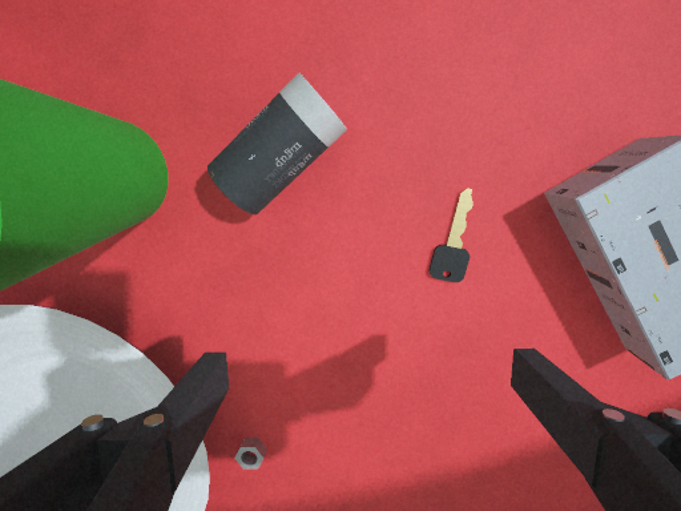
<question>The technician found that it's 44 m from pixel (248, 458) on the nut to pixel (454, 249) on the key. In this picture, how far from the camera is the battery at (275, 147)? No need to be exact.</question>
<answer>0.17 m</answer>
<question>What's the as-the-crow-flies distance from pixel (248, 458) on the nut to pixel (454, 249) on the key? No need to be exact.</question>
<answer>I think there's been a mix-up: it looks like 0.18 m, not 44 m.</answer>
